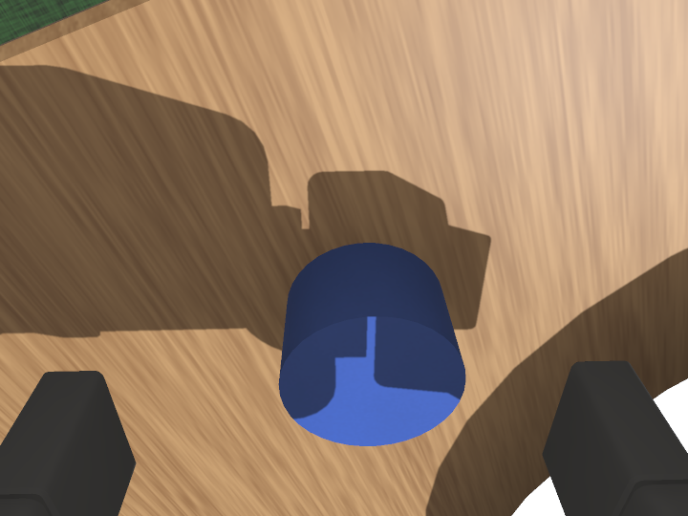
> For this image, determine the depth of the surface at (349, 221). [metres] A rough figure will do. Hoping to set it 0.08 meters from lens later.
Around 0.1 meters.
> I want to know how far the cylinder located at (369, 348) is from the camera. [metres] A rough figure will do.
Around 0.09 meters.
